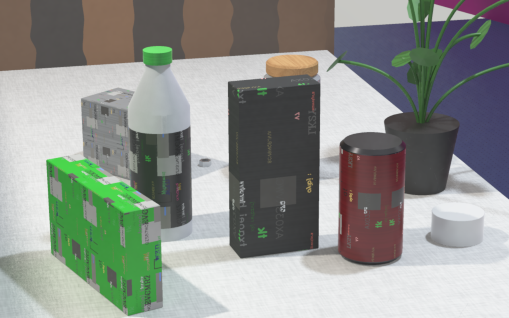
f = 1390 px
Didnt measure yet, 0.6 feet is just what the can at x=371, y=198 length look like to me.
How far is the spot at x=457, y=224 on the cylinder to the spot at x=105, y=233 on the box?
approximately 1.2 feet
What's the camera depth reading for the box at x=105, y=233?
approximately 4.2 feet
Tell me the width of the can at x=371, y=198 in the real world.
approximately 0.2 feet
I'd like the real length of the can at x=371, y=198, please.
approximately 0.4 feet
